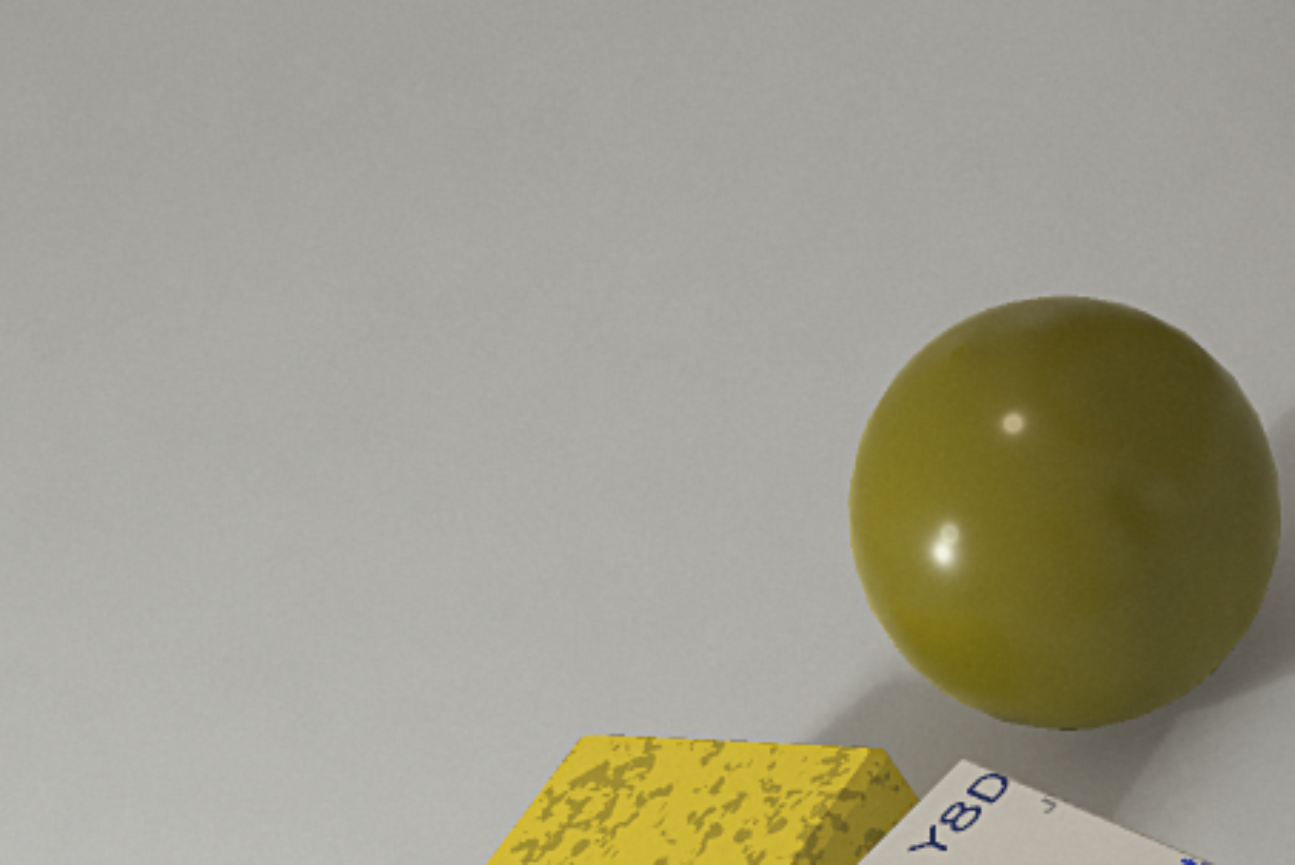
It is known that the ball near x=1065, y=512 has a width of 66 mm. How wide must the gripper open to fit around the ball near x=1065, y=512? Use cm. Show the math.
Physical size = 6.6 cm (as stated)
Answer: 6.6 cm
